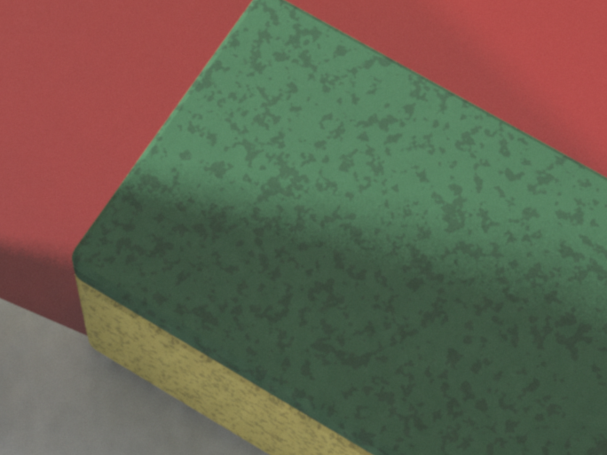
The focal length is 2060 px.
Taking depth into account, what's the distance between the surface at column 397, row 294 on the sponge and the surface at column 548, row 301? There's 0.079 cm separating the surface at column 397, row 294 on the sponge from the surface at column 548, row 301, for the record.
I think there's been a mix-up: it looks like 2.4 cm, not 0.079 cm.
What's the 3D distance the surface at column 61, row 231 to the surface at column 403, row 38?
~7.4 cm
